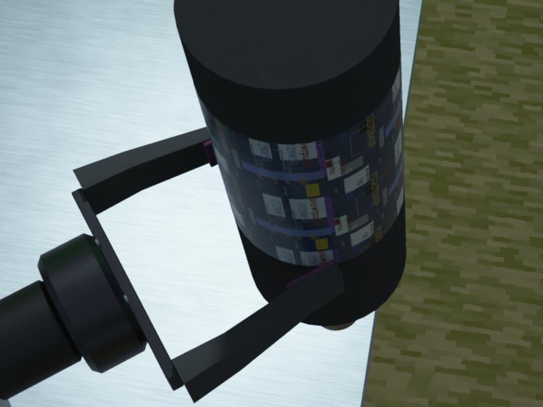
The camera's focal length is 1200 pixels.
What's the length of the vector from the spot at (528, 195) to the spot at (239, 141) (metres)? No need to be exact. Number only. 1.53
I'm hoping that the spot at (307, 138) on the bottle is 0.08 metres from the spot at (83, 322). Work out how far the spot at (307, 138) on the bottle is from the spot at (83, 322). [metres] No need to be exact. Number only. 0.15
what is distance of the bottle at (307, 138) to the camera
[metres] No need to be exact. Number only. 0.48
